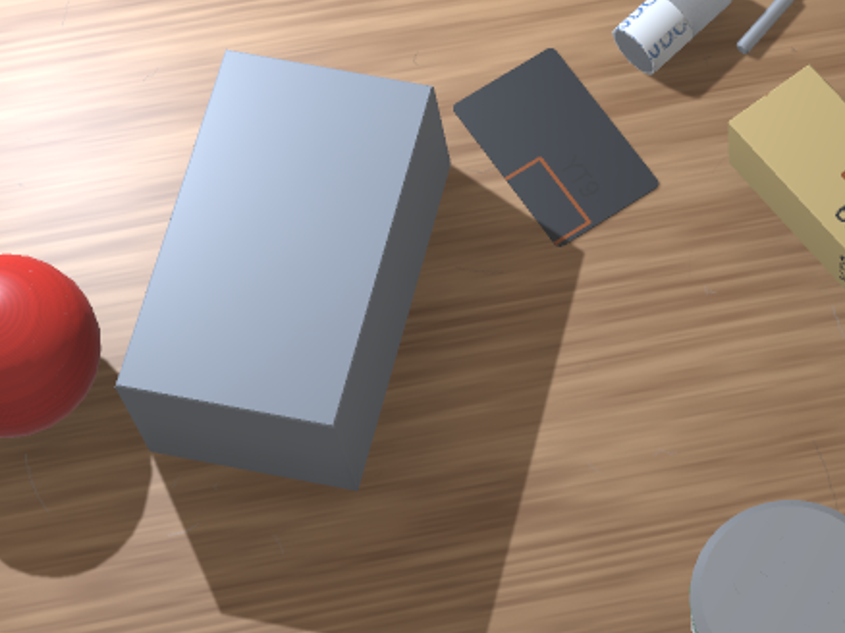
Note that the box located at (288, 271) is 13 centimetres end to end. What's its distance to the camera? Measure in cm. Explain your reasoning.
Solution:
True span ~ 13.0 cm (as stated)
Opposite edges: (229, 465), (341, 70)
Apparent span = sqrt((341 - 229)**2 + (465 - 70)**2) = 411 px
Focal length ~ 2720 px
Distance = focal length * true span / apparent span = 2720 * 13.0 / 411 = 86.0 cm
